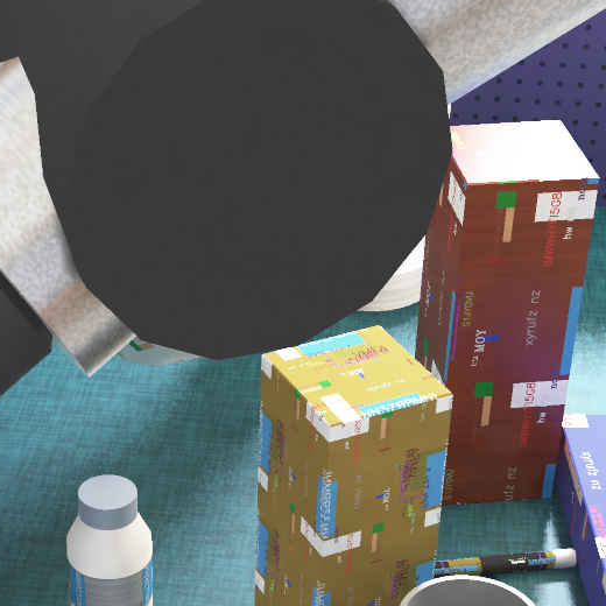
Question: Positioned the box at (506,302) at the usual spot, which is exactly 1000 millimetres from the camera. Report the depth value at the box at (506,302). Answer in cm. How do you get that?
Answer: Distance from the camera = 100.0 cm, as given
There's nothing to calculate: the depth is 100.0 cm.
